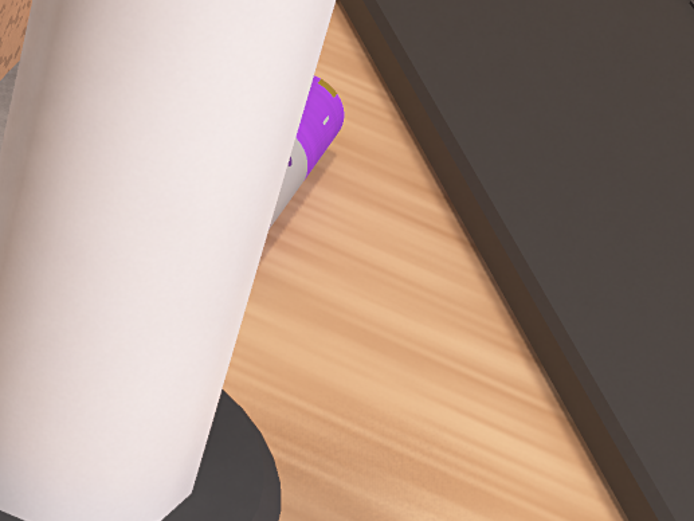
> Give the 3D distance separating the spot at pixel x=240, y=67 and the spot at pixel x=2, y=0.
roughly 19.8 centimetres
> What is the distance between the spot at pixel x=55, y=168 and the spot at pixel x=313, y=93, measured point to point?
roughly 19.6 centimetres
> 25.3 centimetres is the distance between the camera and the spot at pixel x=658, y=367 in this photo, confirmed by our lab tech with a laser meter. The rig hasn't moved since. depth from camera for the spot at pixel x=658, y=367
25.3 centimetres
